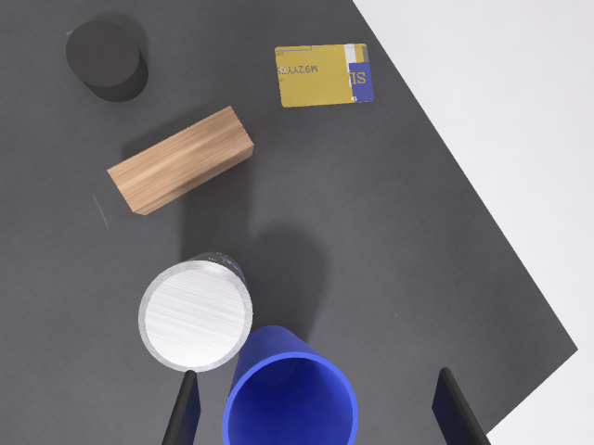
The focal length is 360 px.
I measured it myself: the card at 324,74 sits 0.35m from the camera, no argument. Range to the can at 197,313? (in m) That's 0.182m.
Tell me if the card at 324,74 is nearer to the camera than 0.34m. no
